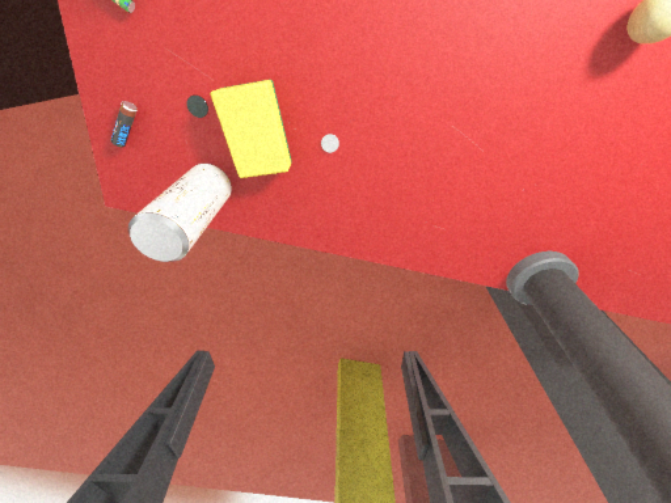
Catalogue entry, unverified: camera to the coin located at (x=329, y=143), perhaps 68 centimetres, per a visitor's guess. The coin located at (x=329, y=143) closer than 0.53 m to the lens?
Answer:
yes
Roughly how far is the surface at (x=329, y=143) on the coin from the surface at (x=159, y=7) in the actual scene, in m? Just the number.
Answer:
0.199
